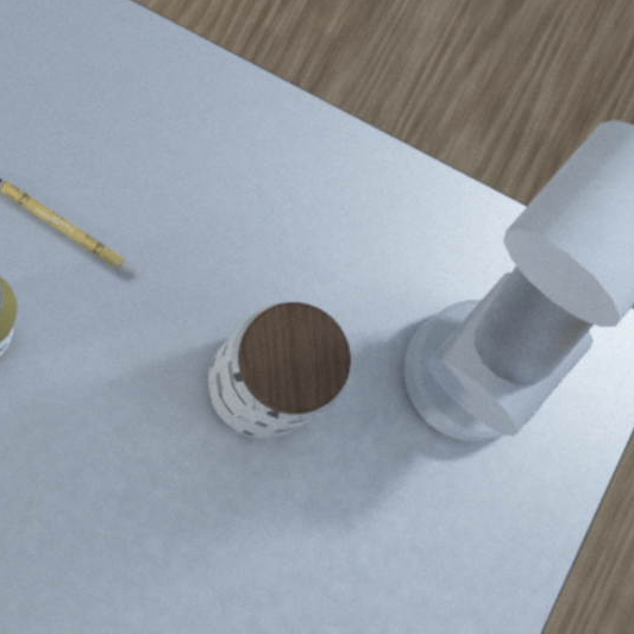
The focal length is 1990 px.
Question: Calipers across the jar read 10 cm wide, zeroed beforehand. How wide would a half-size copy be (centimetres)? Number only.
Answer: 5

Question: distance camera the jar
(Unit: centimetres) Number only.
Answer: 171

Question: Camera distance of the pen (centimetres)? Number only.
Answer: 191

